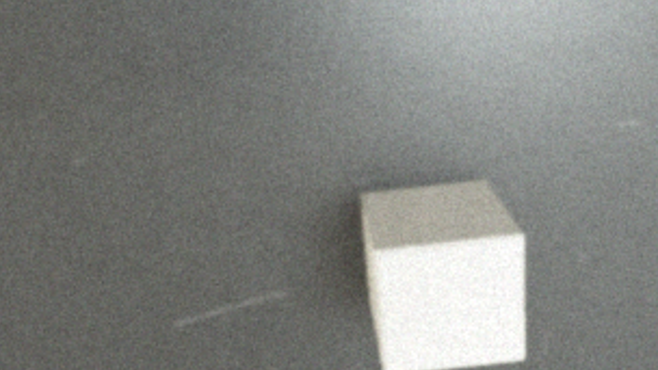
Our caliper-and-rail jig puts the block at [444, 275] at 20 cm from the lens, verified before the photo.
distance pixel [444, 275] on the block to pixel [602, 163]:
8 cm
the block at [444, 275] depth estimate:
20 cm
